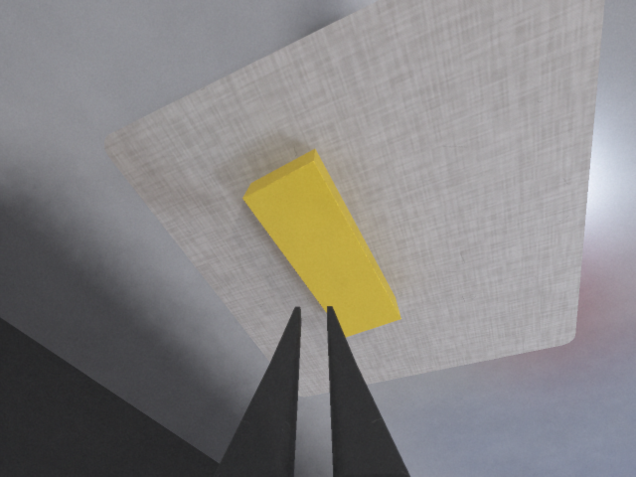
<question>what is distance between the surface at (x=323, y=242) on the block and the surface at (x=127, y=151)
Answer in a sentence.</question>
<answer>Going straight from the surface at (x=323, y=242) on the block to the surface at (x=127, y=151) covers 12.1 centimeters.</answer>
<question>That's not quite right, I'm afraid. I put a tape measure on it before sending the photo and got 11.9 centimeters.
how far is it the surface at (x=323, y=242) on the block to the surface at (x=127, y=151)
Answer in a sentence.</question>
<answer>The surface at (x=323, y=242) on the block and the surface at (x=127, y=151) are 11.9 centimeters apart.</answer>
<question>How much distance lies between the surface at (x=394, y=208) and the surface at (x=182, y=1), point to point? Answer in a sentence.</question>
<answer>The Euclidean distance from the surface at (x=394, y=208) to the surface at (x=182, y=1) measures 14.3 centimeters.</answer>
